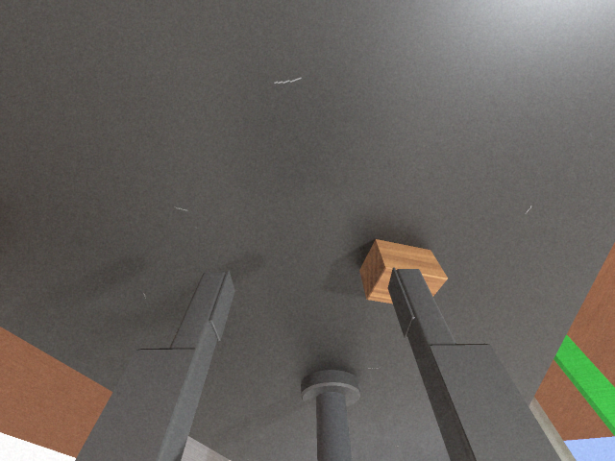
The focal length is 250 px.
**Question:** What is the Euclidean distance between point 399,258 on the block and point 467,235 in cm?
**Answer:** Around 7 cm.

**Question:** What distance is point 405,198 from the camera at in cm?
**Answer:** 20.3 cm from the camera.

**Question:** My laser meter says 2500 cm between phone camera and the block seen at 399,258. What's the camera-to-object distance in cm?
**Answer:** 2500 cm can't be right. It looks like about 21.1 cm.

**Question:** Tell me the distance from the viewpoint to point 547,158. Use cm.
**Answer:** It's 18.4 cm away.

